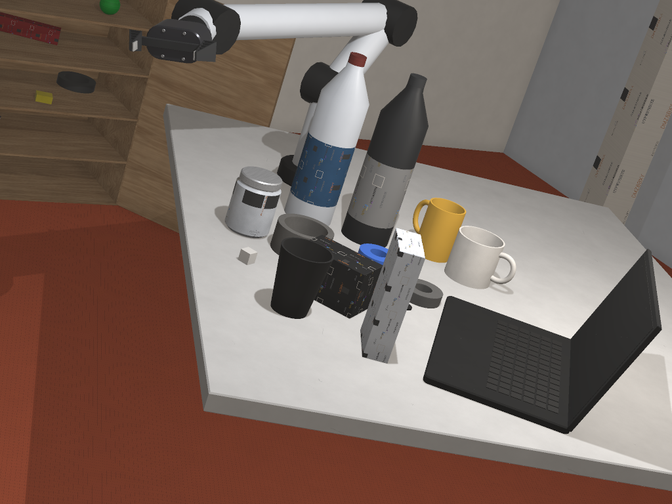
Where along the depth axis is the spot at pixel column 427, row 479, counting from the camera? About 2.88 m
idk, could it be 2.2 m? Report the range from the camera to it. About 2.88 m
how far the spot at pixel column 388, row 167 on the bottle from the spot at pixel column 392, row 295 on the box About 0.44 m
